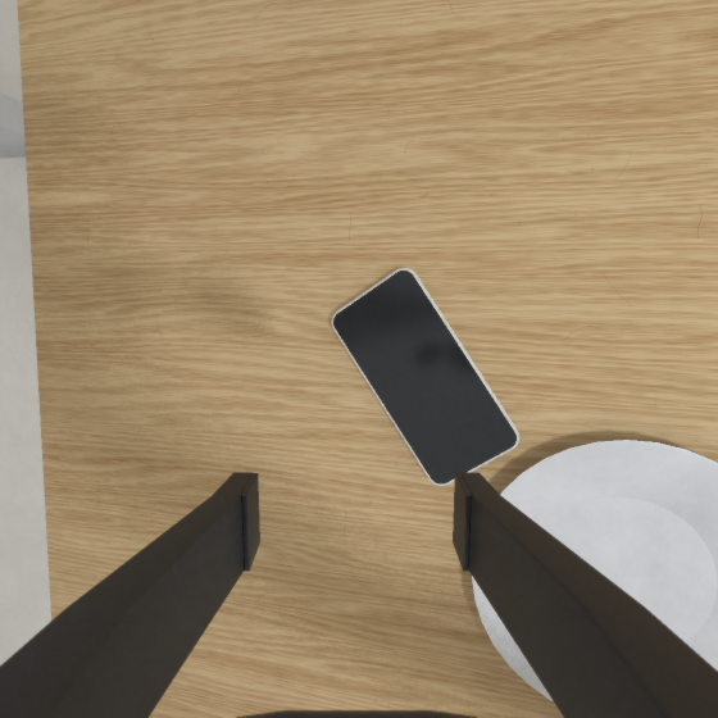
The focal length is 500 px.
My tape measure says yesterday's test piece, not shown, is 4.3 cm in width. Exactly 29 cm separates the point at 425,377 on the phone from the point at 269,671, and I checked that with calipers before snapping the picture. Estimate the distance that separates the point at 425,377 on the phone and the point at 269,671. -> It comes to 29 cm.
